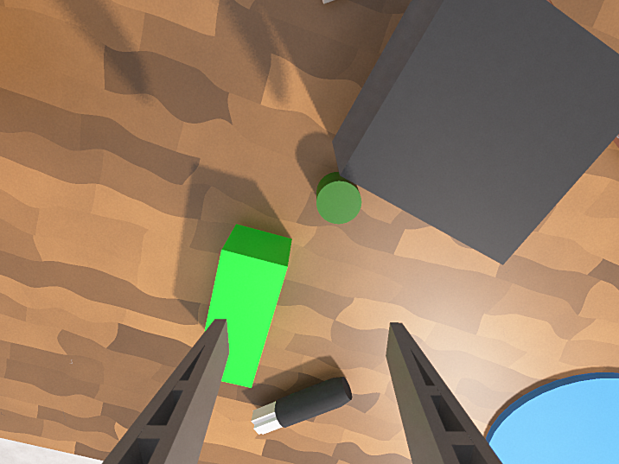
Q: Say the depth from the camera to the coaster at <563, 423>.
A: 192 millimetres
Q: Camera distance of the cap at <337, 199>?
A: 132 millimetres
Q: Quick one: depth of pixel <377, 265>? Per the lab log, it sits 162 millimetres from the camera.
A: 162 millimetres
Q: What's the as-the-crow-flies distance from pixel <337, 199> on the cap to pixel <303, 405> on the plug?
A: 114 millimetres
